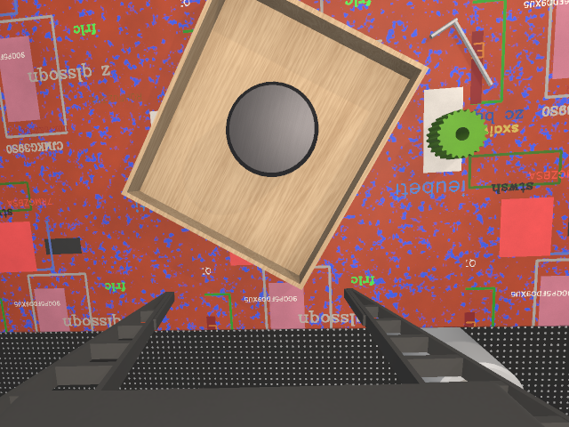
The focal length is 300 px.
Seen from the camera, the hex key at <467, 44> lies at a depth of 11.7 inches.
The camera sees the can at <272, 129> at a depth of 10.7 inches.
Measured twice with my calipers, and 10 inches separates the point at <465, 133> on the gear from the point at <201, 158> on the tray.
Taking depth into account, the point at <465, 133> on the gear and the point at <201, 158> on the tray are 10 inches apart.
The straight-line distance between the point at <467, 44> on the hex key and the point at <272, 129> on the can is 7.8 inches.
